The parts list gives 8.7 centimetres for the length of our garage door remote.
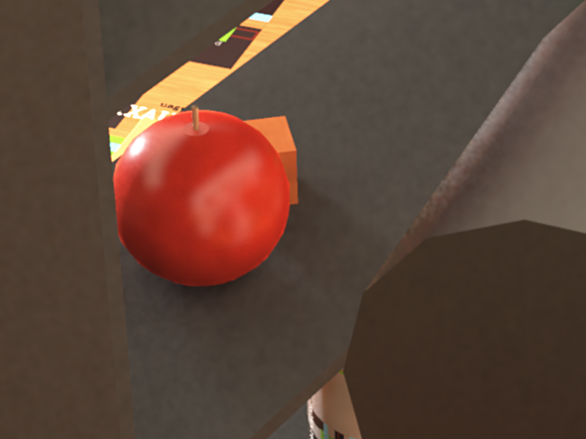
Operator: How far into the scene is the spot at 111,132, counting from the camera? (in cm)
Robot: 304.7cm
